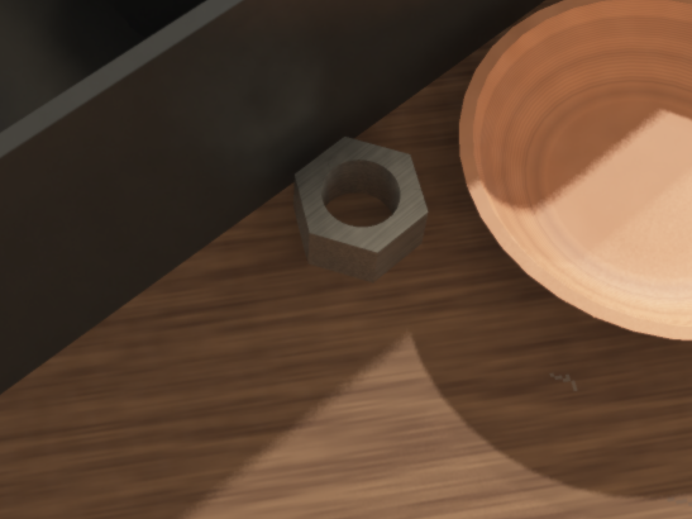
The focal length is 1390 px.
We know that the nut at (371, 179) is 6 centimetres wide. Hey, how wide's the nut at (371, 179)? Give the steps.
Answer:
Actual size = 6.0 cm, as given
So the width is 6.0 cm.
